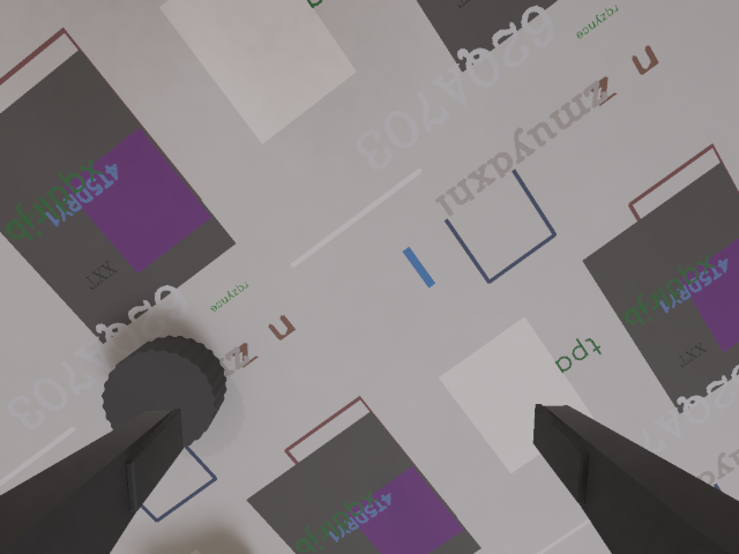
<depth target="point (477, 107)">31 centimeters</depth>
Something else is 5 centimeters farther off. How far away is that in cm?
36 centimeters.
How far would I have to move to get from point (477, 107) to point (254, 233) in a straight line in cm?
18.1 centimeters.
